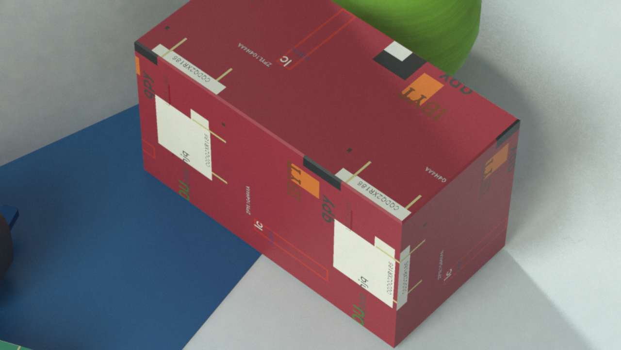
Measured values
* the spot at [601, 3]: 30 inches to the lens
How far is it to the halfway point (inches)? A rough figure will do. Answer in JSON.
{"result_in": 15}
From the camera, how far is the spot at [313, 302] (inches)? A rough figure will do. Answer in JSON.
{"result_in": 26}
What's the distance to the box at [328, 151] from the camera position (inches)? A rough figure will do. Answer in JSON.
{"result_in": 25}
